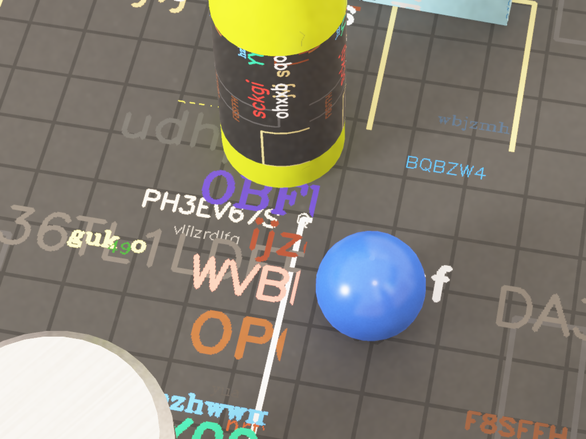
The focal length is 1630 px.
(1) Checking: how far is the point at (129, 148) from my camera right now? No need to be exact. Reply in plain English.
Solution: About 0.65 m from the camera.
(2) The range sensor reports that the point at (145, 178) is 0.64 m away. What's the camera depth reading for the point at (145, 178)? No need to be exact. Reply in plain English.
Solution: The depth is 0.64 m.
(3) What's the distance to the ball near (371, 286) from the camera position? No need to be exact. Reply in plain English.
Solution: It's 0.57 m away.
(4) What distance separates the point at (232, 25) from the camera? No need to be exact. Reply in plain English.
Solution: 0.56 m.
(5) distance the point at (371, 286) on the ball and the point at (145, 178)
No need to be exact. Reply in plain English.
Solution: I get 0.12 m.
